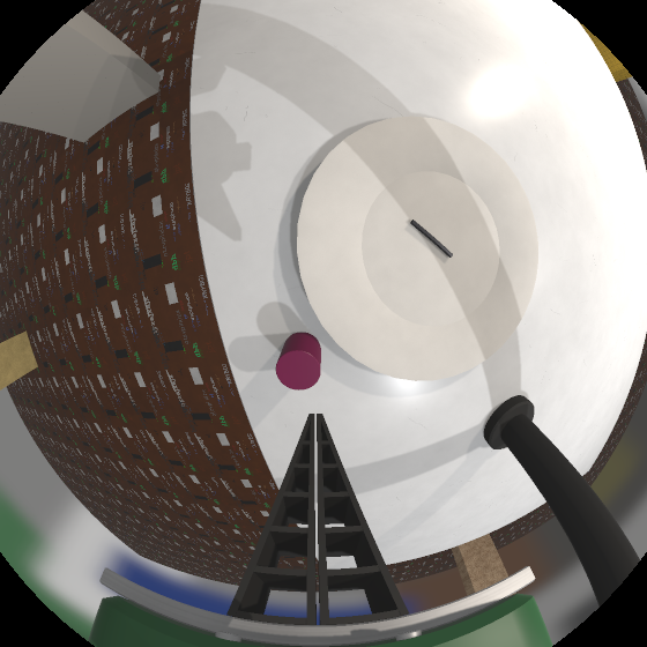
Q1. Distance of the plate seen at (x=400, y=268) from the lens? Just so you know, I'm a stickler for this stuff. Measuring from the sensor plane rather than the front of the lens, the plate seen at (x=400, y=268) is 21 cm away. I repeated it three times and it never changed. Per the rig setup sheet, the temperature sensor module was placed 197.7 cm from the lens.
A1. 21 cm

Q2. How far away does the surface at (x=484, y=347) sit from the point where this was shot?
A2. approximately 22.4 cm

